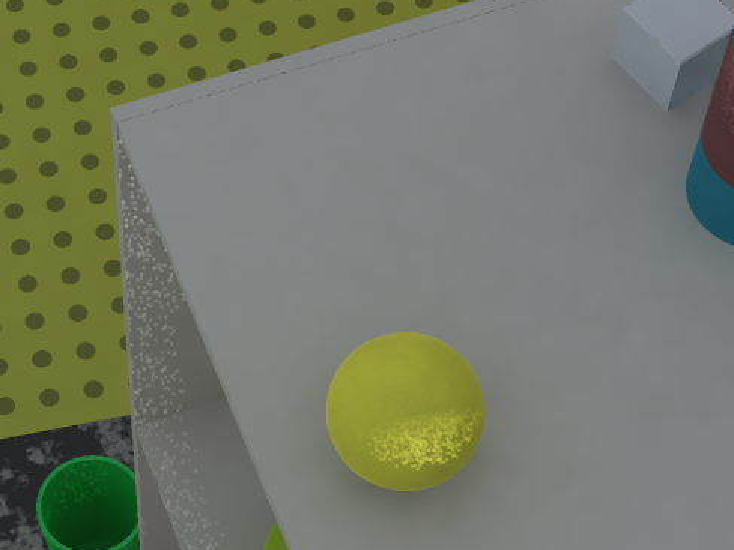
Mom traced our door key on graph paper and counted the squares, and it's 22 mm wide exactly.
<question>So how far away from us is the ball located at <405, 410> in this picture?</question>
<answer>~900 mm</answer>
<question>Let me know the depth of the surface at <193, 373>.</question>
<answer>~1267 mm</answer>
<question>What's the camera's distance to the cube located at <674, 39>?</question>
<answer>~1025 mm</answer>
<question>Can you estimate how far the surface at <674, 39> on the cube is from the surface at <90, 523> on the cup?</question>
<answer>~693 mm</answer>
